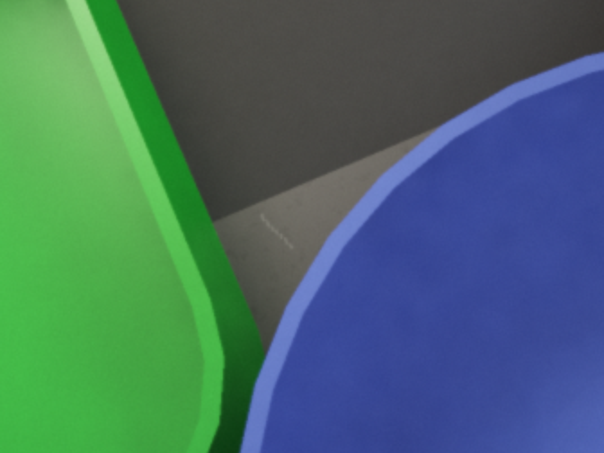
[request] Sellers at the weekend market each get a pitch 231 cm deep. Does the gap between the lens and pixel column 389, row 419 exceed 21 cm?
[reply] no
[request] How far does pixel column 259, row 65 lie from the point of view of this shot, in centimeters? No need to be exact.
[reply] 21
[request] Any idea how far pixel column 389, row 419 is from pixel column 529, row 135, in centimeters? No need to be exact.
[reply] 6
